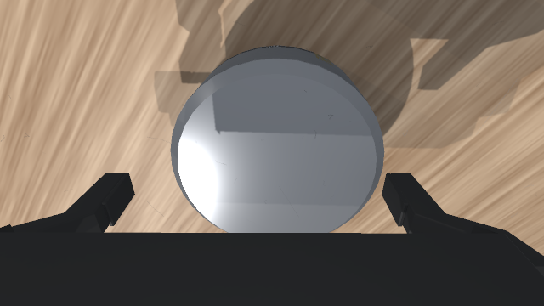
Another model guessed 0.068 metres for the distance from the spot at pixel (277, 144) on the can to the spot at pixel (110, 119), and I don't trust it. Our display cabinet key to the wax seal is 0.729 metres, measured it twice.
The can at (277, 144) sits 0.111 metres from the camera.
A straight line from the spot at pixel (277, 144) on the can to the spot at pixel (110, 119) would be 0.09 metres long.
